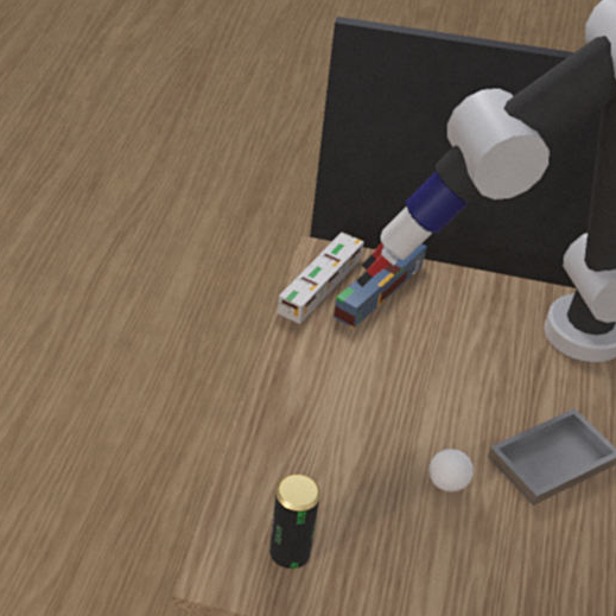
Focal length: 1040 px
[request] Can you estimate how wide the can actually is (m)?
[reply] 0.05 m
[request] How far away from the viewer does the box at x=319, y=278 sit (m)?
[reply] 1.63 m
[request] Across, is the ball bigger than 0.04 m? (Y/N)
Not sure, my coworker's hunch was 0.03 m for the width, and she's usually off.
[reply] Y
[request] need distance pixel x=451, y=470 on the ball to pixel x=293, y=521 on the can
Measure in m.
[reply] 0.26 m
